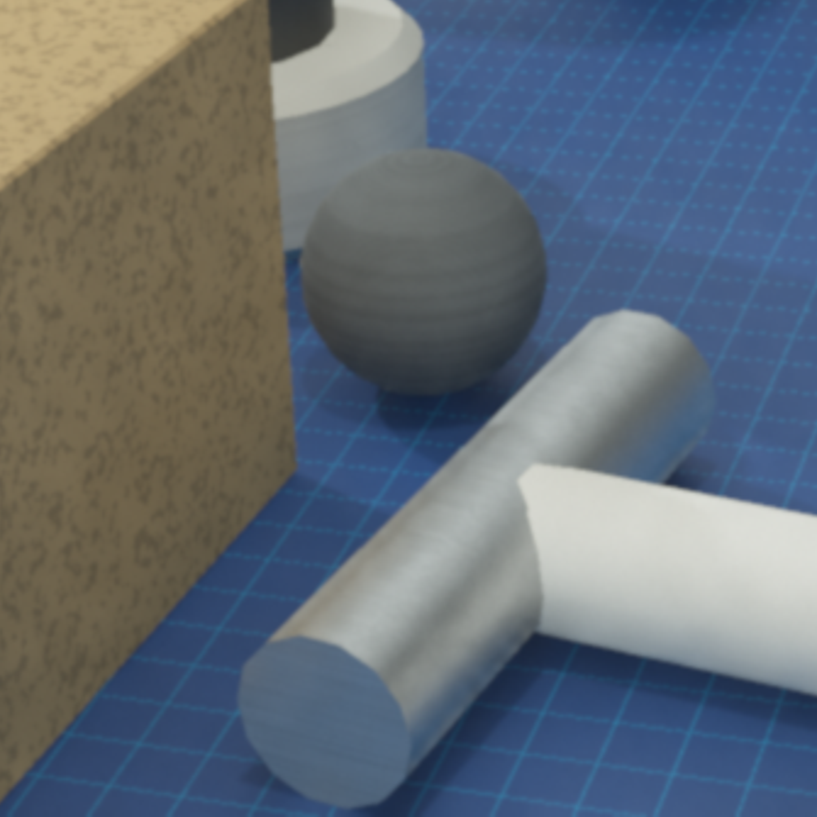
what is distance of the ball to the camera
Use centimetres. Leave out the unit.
51.1

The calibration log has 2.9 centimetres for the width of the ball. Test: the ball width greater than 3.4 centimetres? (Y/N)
N

